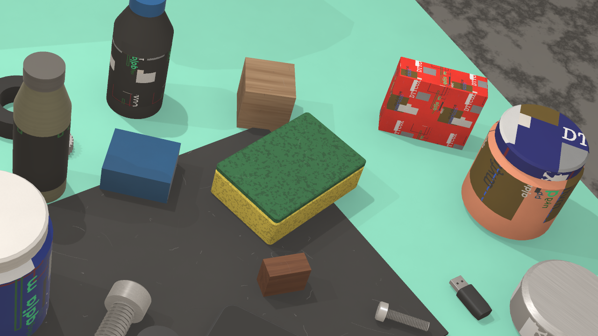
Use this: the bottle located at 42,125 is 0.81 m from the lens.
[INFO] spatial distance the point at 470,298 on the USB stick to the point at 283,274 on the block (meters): 0.182
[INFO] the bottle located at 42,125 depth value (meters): 0.81
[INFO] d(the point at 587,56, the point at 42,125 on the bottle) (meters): 2.34
